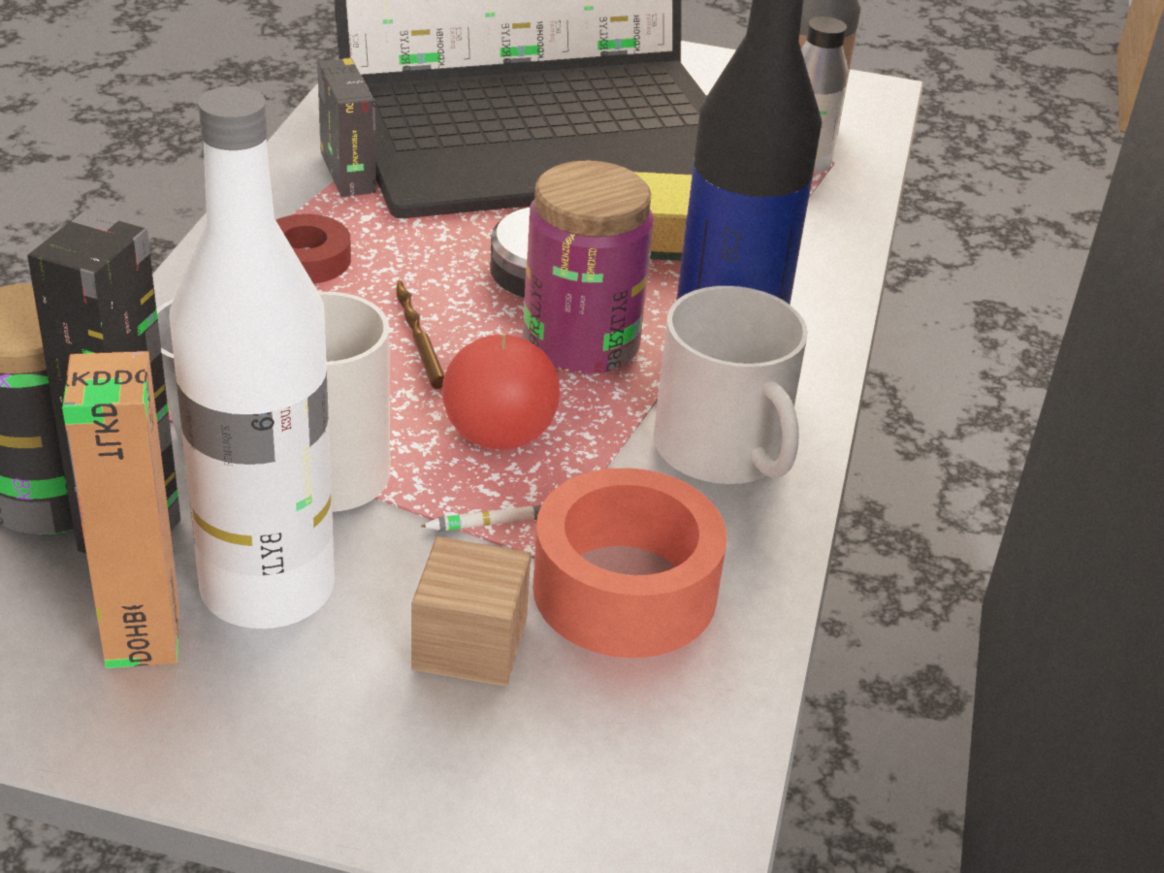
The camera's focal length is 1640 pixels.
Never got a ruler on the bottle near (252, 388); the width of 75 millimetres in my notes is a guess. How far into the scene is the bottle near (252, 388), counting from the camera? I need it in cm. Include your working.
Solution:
True span ≈ 7.4 cm
Edge pixels: (173, 360), (325, 354)
Apparent span = √((325 − 173)² + (360 − 354)²) = 152 px
Distance = focal length × true span / apparent span = 1640 × 7.4 / 152 = 79.8 cm
